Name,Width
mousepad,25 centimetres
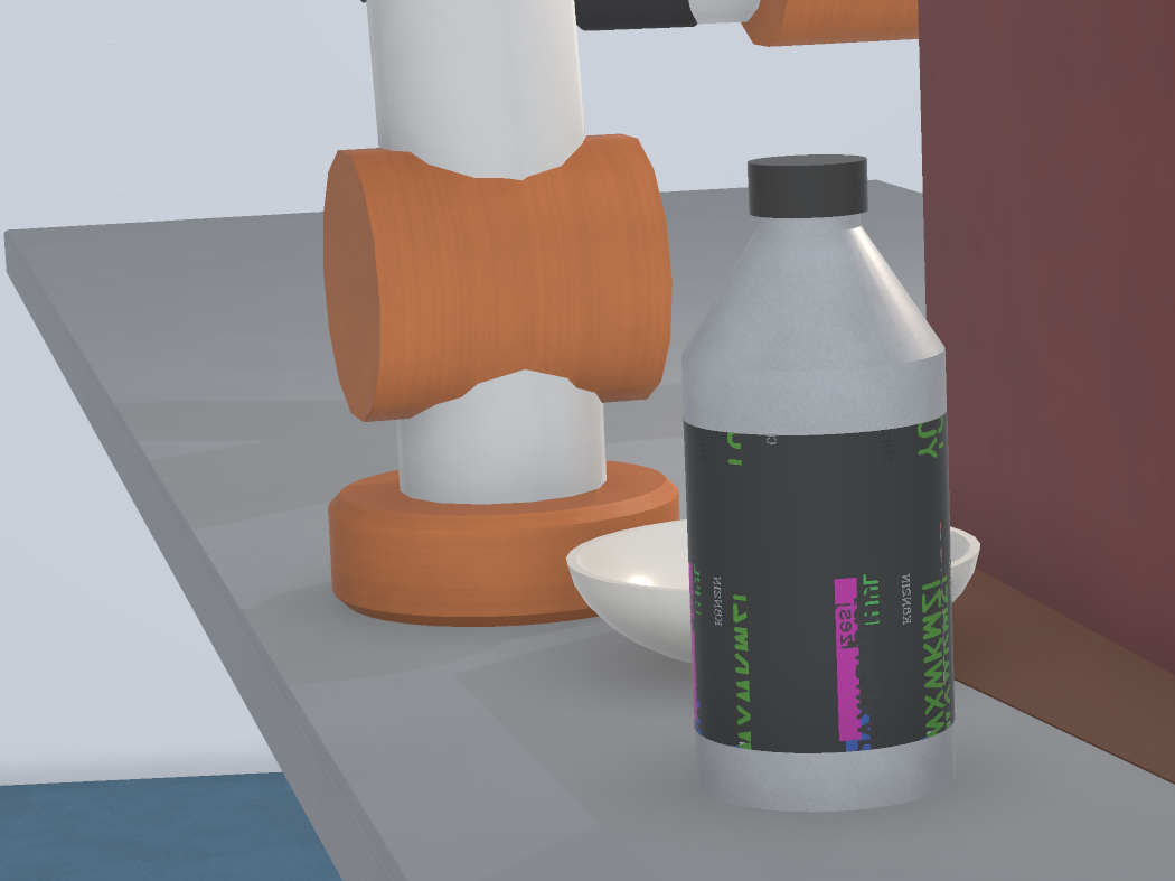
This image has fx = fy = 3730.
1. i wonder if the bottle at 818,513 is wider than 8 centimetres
Nope
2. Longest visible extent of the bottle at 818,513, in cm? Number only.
16
